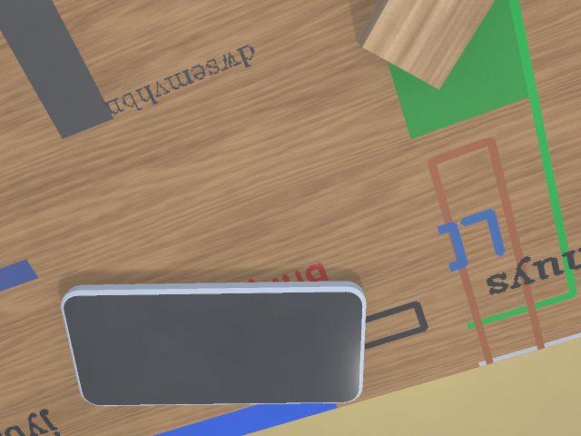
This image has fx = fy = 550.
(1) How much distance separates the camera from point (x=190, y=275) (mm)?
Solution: 263 mm
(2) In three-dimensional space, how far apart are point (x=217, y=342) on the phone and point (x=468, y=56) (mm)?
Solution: 173 mm
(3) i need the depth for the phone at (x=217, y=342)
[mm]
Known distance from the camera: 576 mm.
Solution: 576 mm
